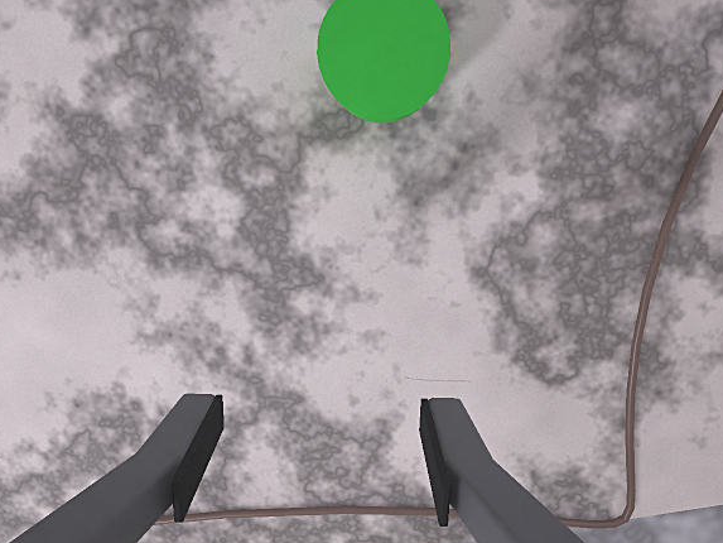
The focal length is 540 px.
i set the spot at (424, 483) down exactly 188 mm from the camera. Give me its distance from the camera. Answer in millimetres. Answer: 188 mm
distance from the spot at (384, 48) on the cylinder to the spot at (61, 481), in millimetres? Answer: around 184 mm
